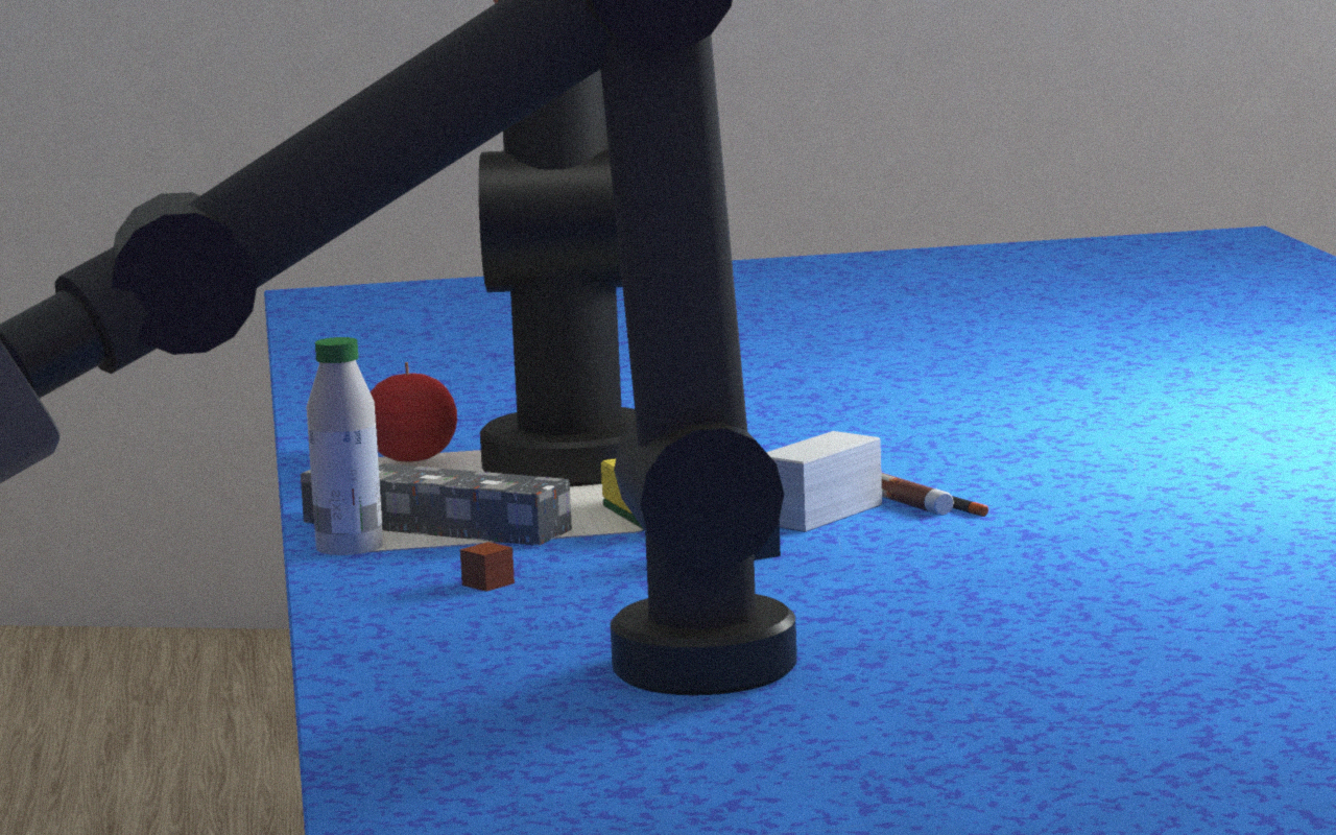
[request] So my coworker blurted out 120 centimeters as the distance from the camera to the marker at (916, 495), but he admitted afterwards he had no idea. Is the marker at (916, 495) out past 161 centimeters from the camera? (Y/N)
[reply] Y
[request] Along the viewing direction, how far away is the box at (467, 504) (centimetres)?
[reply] 215
